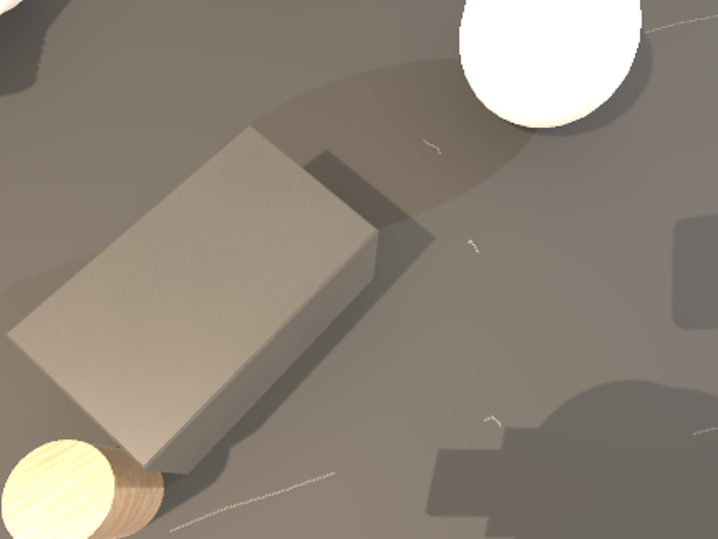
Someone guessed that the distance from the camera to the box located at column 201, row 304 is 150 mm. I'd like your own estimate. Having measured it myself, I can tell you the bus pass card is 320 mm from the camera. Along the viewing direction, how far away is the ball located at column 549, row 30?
190 mm.
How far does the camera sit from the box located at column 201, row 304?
168 mm.
